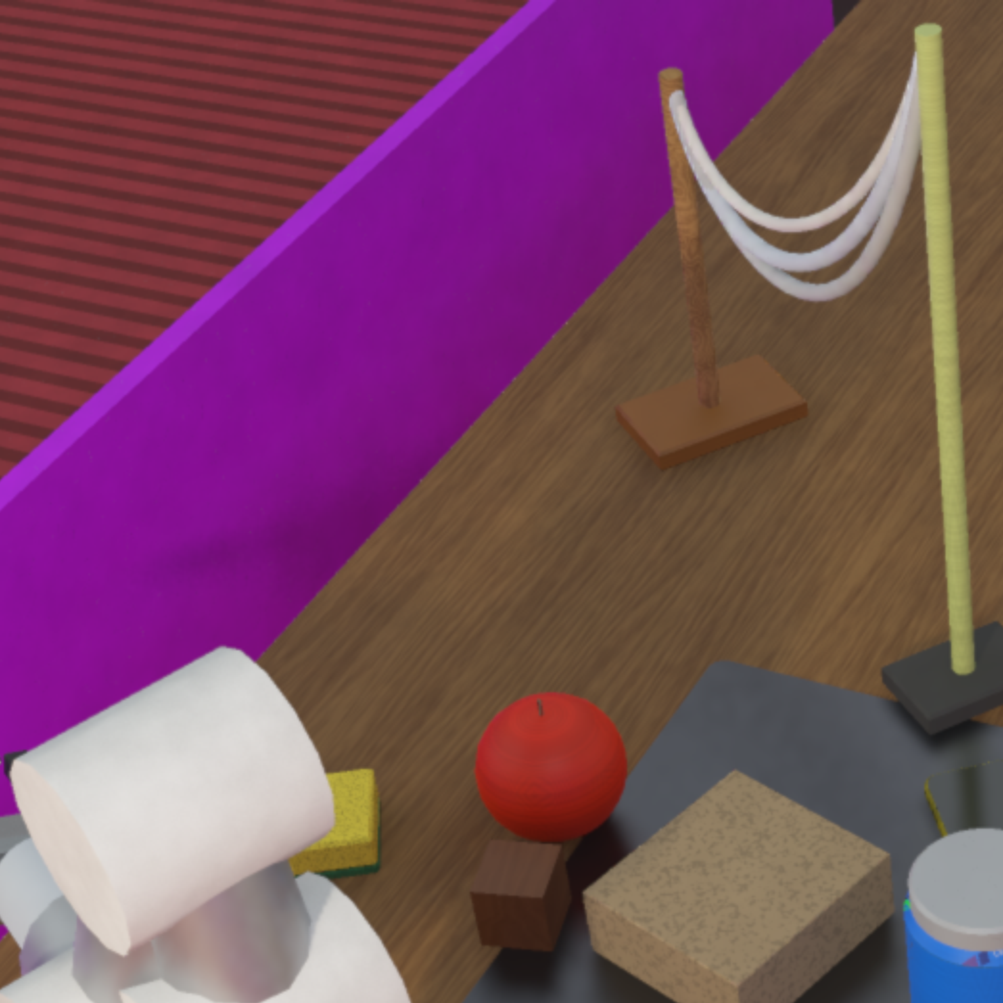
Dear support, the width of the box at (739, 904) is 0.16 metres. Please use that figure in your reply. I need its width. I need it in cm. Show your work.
True size ≈ 16.0 cm, as given
So the width is 16.0 cm.
